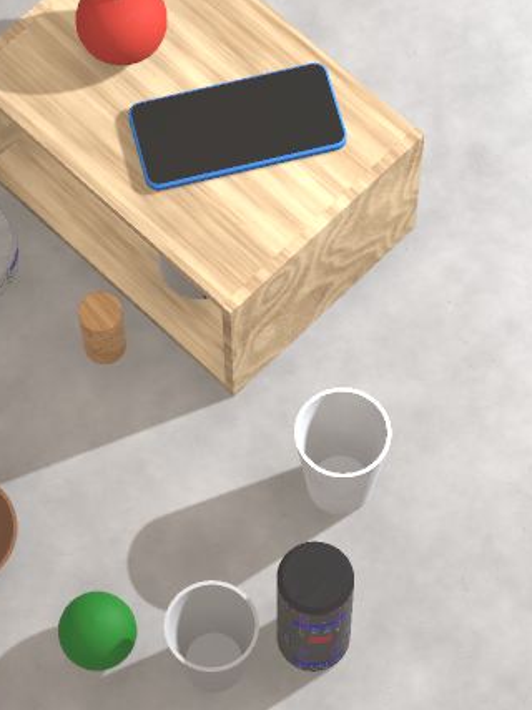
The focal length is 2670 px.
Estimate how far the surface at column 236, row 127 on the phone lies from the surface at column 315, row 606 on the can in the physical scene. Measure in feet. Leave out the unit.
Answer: 1.2
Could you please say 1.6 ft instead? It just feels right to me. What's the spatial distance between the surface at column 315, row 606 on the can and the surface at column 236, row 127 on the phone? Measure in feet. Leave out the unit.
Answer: 1.2
